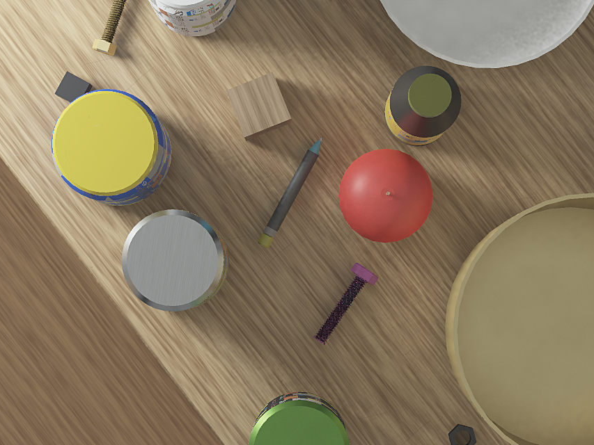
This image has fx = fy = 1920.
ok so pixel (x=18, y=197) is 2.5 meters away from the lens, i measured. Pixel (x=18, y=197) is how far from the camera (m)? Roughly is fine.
2.5 meters

